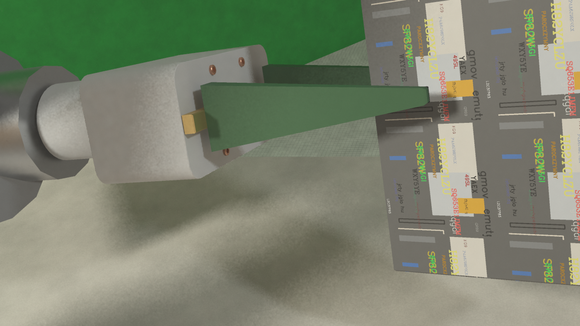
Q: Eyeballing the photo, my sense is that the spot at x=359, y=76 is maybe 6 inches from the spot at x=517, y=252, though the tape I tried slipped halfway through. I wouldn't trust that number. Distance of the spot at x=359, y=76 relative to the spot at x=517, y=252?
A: 4.8 inches
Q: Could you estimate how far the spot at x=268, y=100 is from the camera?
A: 12.7 inches
